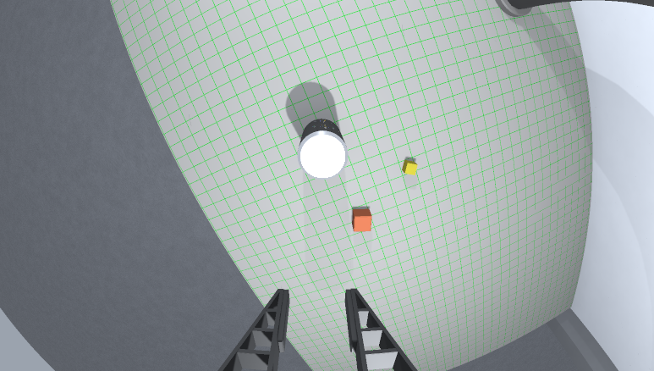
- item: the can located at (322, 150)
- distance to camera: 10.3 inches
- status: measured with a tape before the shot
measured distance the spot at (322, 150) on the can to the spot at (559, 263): 21.6 inches
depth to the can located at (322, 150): 10.3 inches
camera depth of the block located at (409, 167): 13.7 inches
